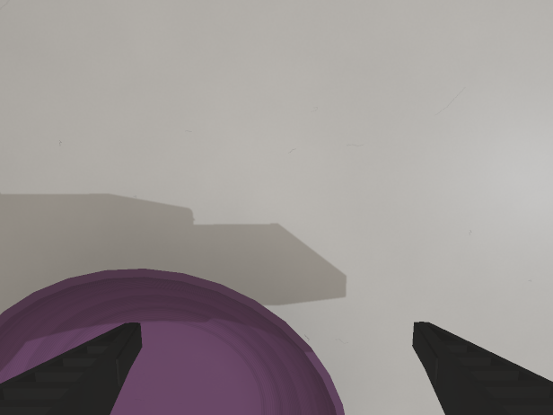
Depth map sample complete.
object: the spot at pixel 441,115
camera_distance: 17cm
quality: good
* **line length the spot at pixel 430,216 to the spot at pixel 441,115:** 4cm.
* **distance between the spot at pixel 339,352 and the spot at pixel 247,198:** 7.8cm.
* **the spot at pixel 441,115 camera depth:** 17cm.
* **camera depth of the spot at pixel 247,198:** 17.7cm.
